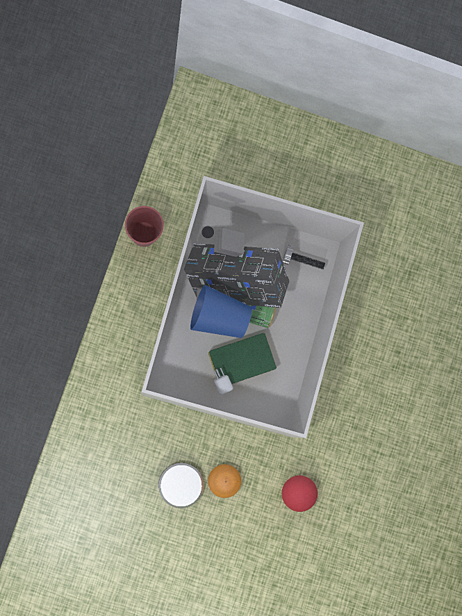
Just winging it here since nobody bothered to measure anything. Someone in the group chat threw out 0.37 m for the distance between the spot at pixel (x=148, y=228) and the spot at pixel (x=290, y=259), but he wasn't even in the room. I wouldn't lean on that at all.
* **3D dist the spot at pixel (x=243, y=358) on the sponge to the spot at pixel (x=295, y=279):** 0.19 m
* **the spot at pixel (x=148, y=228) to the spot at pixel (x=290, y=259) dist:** 0.29 m
